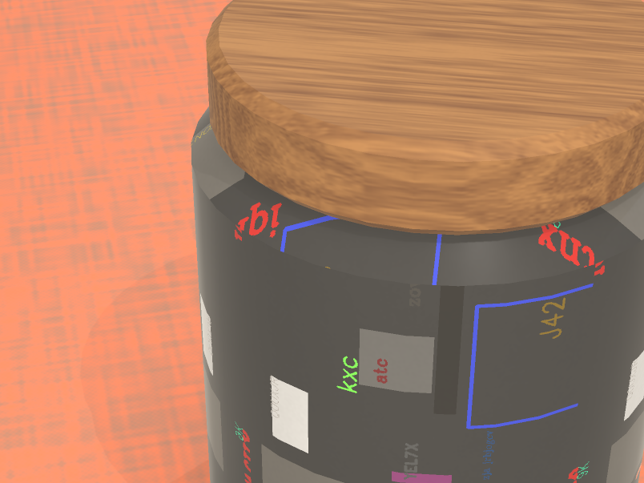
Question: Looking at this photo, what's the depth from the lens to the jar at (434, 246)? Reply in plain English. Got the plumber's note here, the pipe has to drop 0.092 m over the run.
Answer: The distance between the lens and the jar at (434, 246) is 0.196 m.

